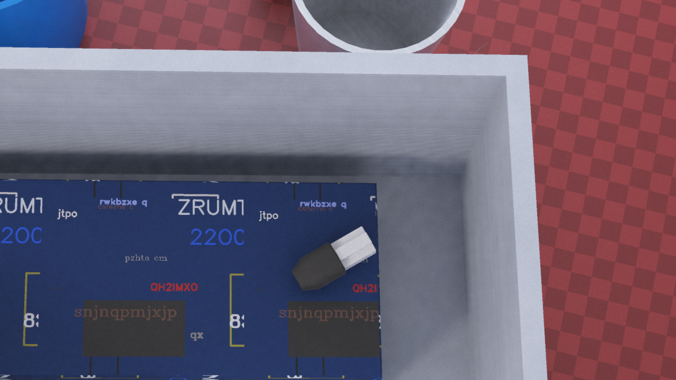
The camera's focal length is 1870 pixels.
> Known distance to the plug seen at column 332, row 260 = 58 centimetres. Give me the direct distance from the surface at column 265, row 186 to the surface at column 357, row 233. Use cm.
4 centimetres
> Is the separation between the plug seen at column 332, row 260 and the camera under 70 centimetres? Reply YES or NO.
YES
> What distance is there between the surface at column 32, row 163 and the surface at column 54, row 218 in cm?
3 centimetres
